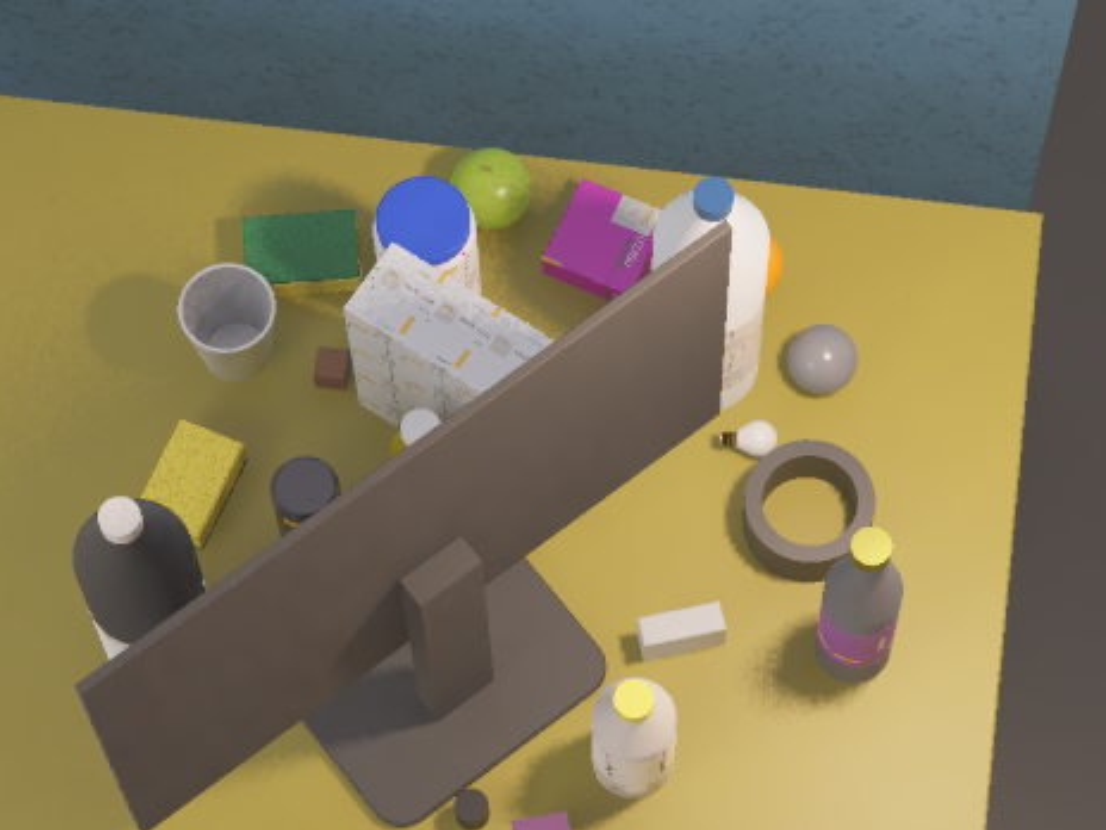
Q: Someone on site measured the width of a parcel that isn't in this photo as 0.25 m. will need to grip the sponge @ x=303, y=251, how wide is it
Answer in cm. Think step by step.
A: Depth ≈ 299.2 cm
Endpoints: (246, 257), (358, 249)
Apparent size = √((358 - 246)² + (257 - 249)²) = 112 px
Focal length ≈ 3690 px
True size = depth · apparent size / focal length = 299.2 · 112 / 3690 = 9.1 cm
